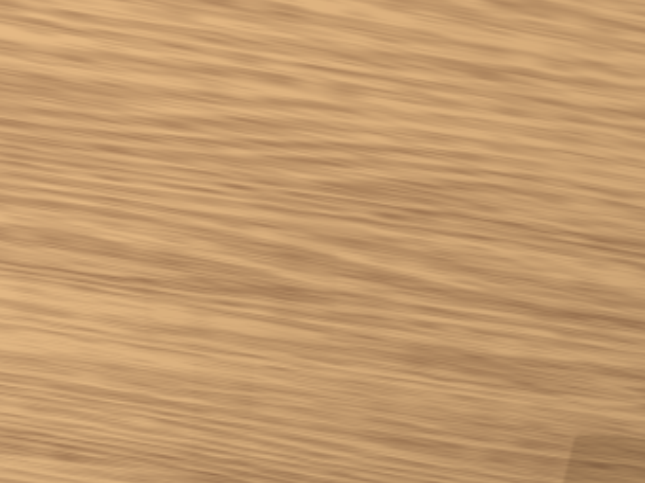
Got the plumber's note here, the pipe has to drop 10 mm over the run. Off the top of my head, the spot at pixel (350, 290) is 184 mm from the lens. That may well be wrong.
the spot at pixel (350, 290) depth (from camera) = 158 mm.
